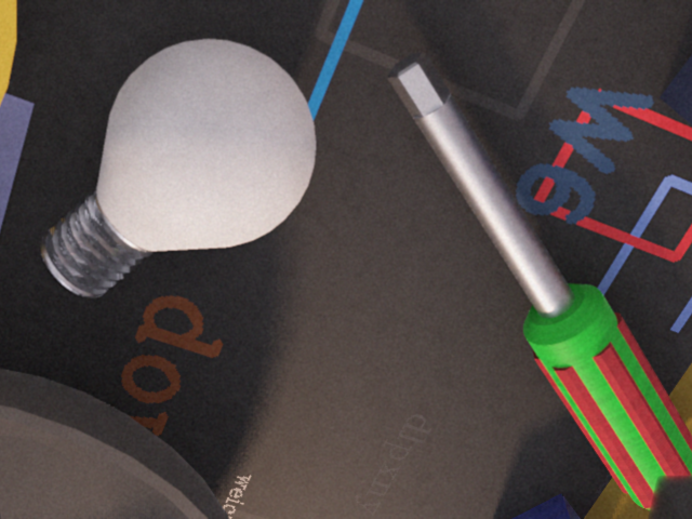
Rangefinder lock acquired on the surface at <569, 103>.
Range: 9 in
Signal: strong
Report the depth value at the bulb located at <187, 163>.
7 in.

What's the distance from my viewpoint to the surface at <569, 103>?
9 in.

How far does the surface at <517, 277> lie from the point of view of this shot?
9 in.

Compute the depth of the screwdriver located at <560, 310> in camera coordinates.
9 in.

